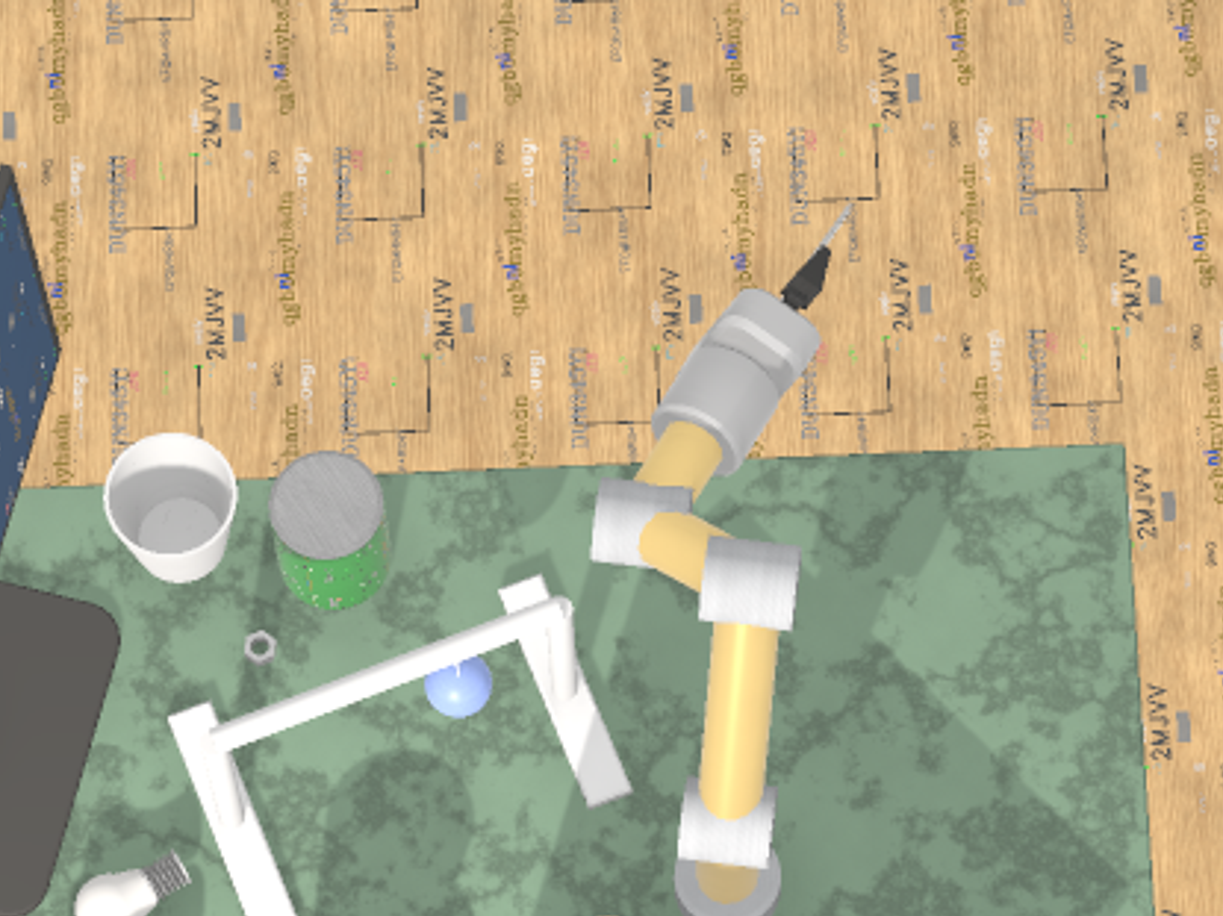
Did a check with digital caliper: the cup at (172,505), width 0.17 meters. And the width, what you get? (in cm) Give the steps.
Physical size ≈ 17.0 cm, as given
Answer: 17.0 cm
